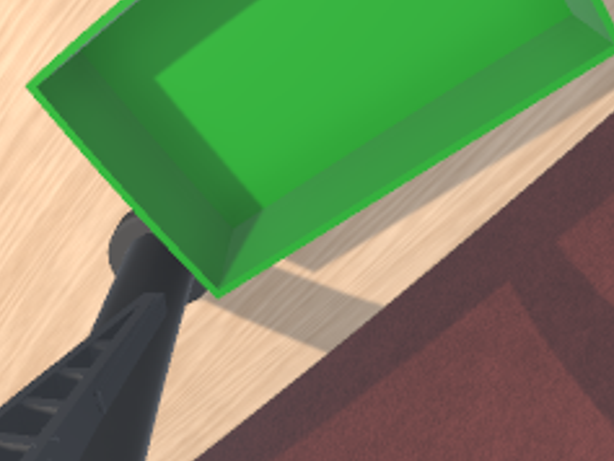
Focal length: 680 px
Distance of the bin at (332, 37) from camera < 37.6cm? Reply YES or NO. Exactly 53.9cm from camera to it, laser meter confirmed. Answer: NO
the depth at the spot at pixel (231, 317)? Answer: 69.2cm
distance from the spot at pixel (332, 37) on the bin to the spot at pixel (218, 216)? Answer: 19.4cm
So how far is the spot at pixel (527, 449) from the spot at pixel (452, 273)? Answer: 48.8cm
